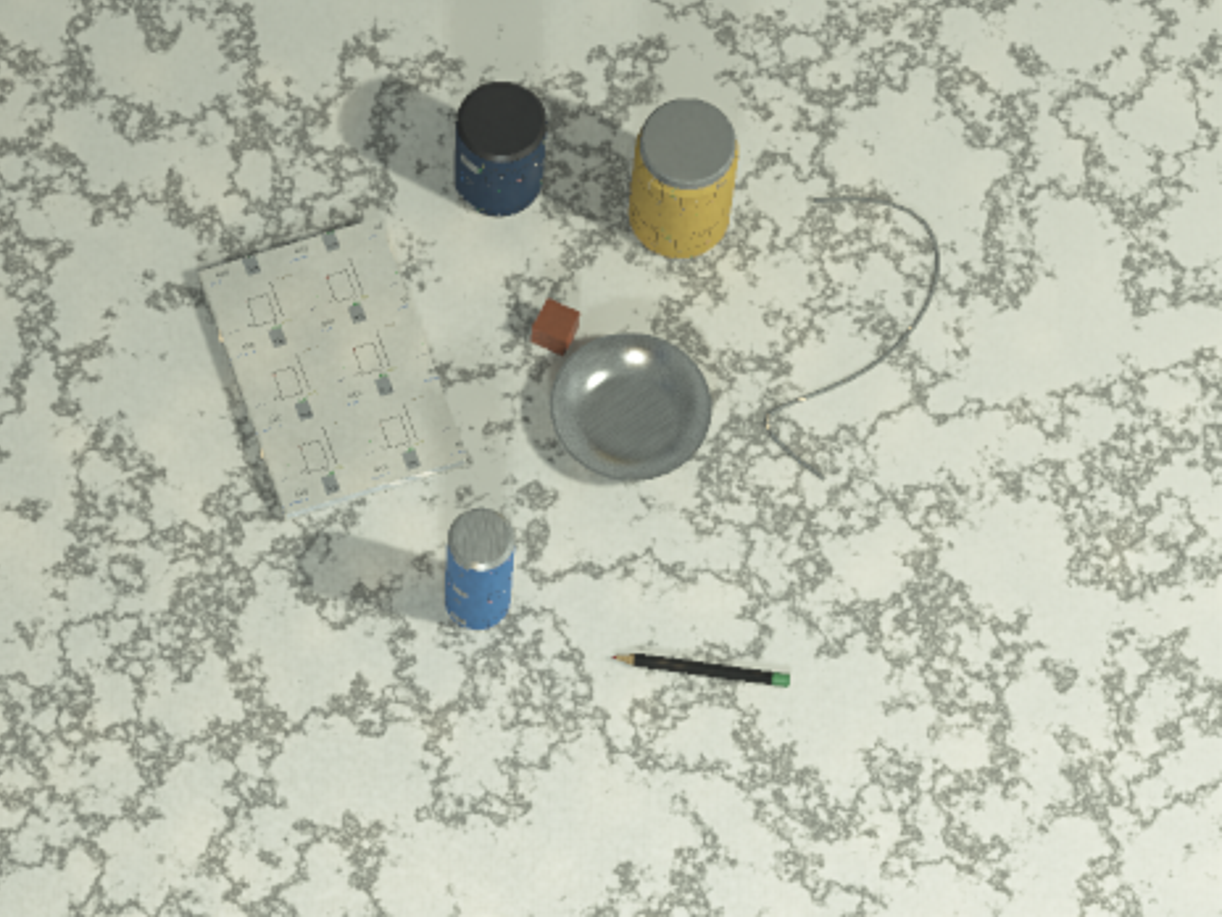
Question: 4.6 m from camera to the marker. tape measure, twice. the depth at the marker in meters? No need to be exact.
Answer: 4.6 m

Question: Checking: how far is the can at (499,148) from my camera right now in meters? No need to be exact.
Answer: 4.7 m

